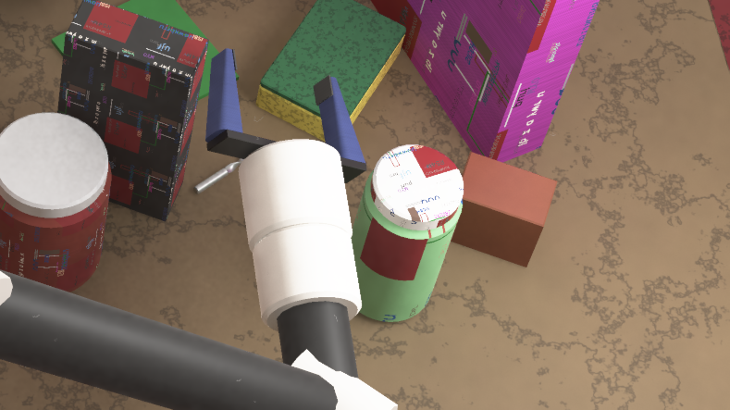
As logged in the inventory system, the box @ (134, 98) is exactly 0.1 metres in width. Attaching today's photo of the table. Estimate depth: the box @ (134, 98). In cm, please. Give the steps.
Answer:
True span = 10.0 cm (your figure)
Edge pixels: (59, 96), (193, 121)
Apparent span = √((193 − 59)² + (121 − 96)²) = 136 px
Focal length ≈ 2340 px
Distance = focal length × true span ÷ apparent span = 2340 × 10.0 ÷ 136 = 172.1 cm
